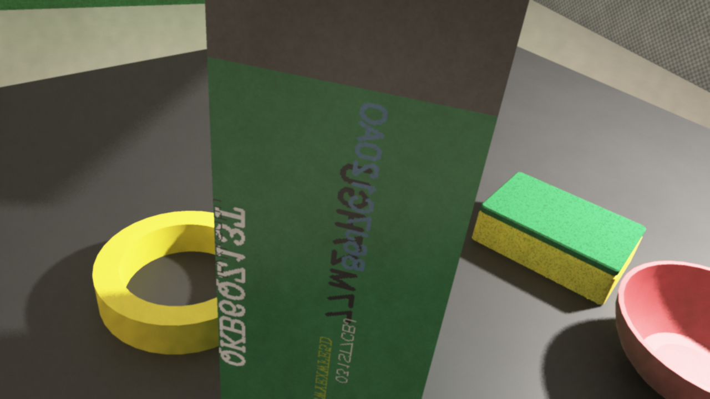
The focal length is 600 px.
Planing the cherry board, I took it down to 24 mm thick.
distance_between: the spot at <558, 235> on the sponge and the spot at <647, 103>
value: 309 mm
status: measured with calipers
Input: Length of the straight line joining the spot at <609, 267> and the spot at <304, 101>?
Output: The spot at <609, 267> and the spot at <304, 101> are 277 mm apart.
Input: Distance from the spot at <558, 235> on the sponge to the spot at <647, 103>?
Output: The direct distance between the spot at <558, 235> on the sponge and the spot at <647, 103> works out to 309 mm.
